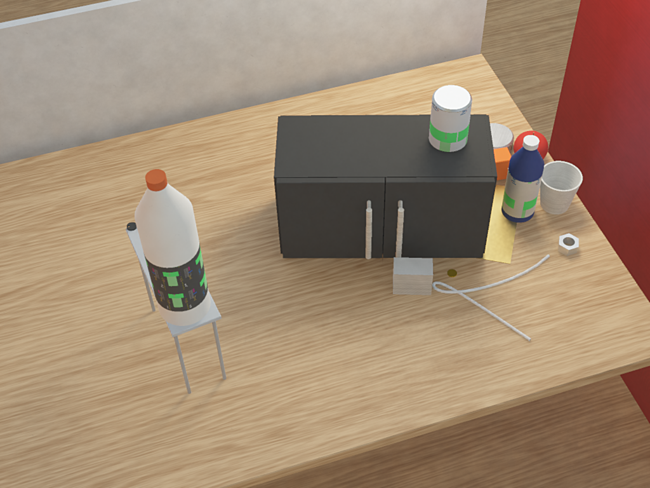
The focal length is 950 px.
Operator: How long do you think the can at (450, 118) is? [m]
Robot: Approximately 0.12 m.
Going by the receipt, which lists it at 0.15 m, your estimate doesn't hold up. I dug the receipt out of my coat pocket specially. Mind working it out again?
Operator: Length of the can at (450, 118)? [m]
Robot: 0.15 m.
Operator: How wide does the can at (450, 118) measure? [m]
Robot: Approximately 0.09 m.
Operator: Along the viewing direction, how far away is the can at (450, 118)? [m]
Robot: Approximately 2.12 m.
